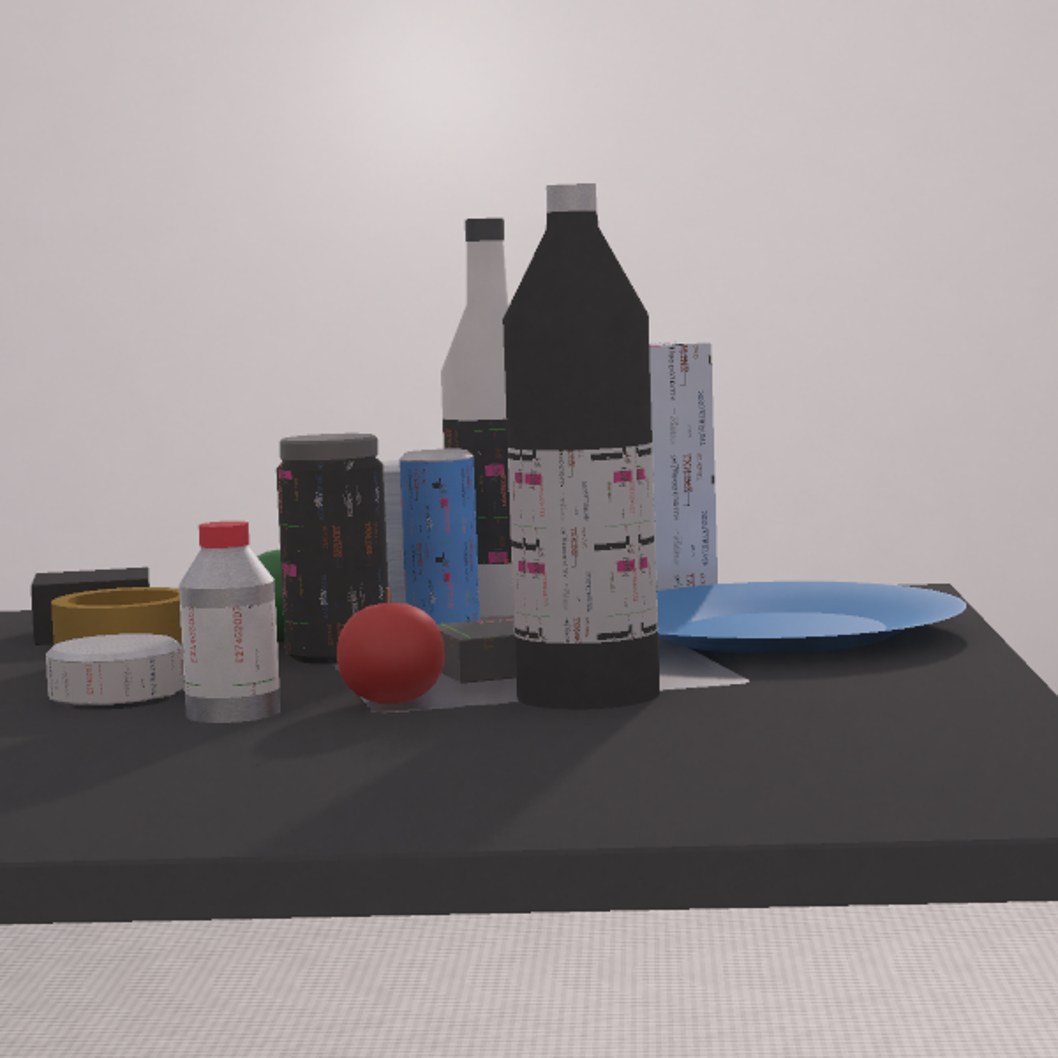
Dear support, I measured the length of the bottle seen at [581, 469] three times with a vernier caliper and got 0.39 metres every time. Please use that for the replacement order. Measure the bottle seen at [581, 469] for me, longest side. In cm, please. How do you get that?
Physical size = 39.0 cm (your figure)
There's nothing to calculate: the length is 39.0 cm.
